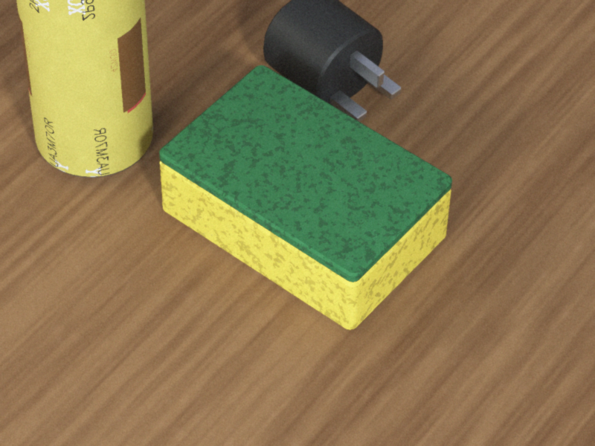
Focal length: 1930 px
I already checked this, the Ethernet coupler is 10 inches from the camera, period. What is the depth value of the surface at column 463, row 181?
34 inches
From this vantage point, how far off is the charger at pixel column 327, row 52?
34 inches
